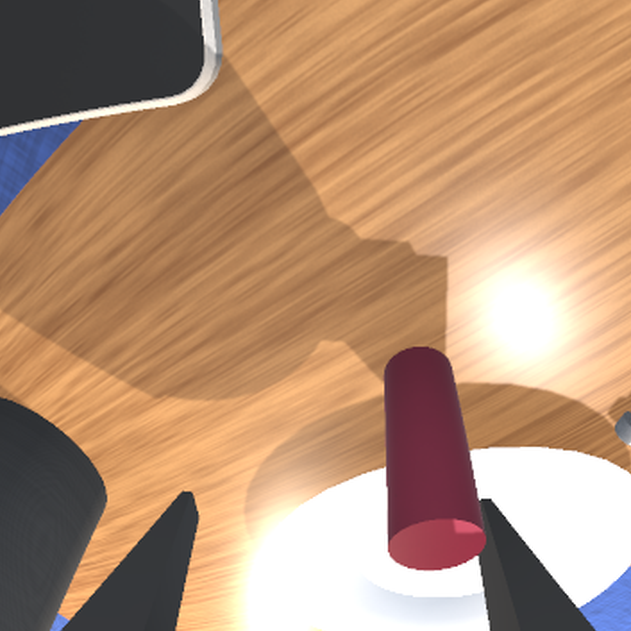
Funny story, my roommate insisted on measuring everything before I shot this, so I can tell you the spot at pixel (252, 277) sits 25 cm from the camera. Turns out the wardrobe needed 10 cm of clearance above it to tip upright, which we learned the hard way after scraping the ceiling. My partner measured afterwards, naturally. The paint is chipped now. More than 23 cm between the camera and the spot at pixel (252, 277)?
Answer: yep
